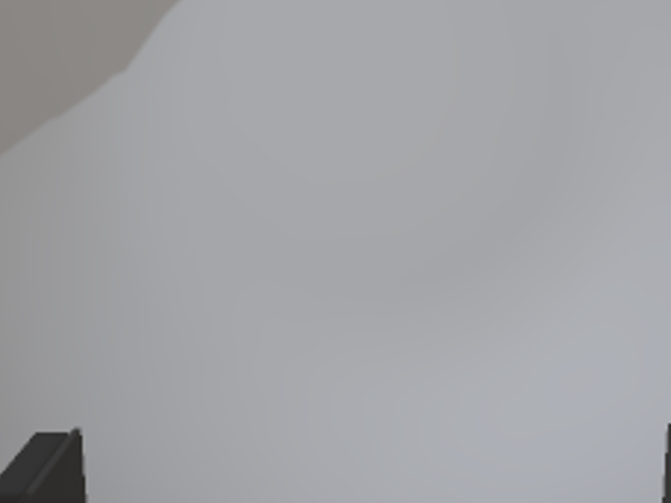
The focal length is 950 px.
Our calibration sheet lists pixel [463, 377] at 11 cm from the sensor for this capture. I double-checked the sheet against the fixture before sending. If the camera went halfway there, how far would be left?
It works out to 5.5 cm.

